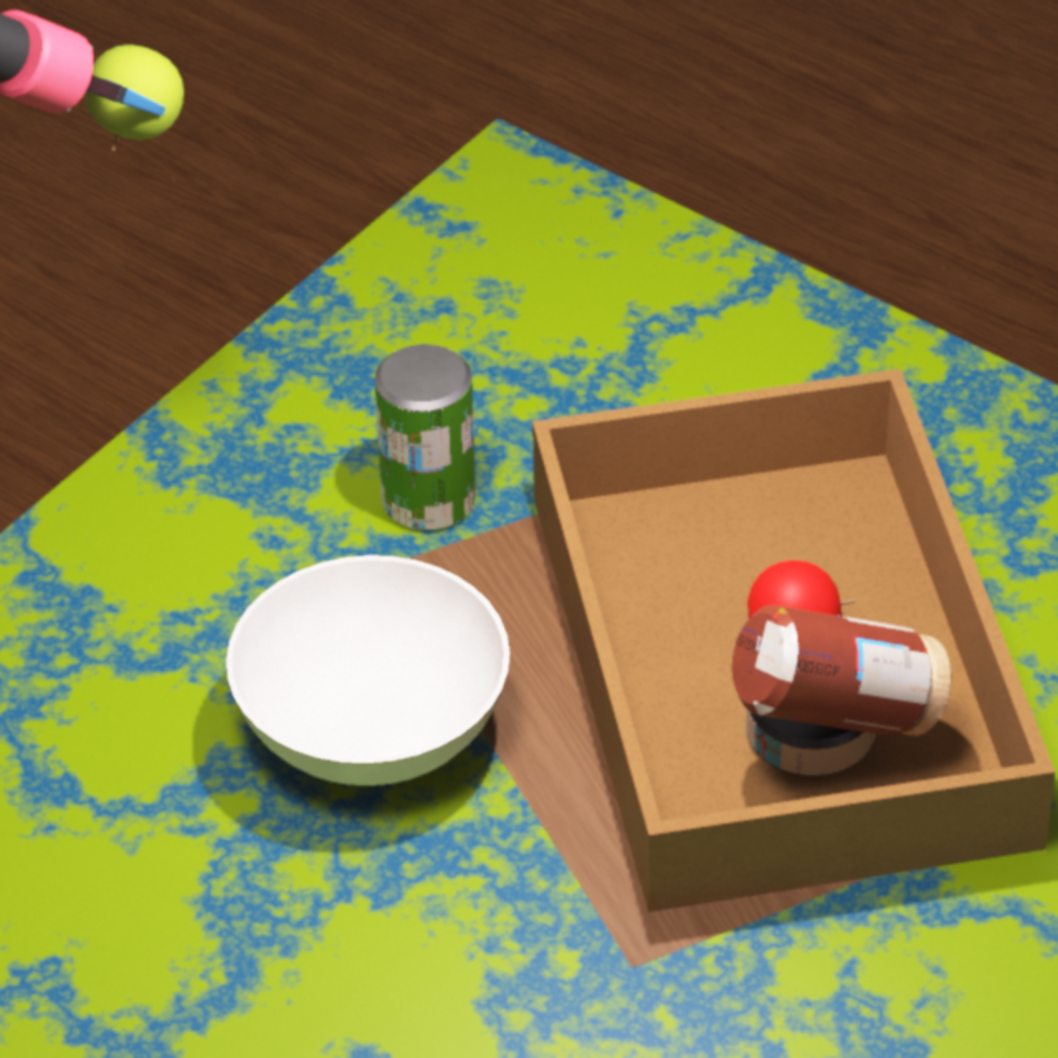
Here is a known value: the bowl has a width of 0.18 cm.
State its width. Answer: About 0.18 metres, going by the photo. Is 0.18 cm a typo?
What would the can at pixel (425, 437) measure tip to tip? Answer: About 0.13 metres
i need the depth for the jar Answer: About 2.49 metres
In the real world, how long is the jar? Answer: About 0.14 metres
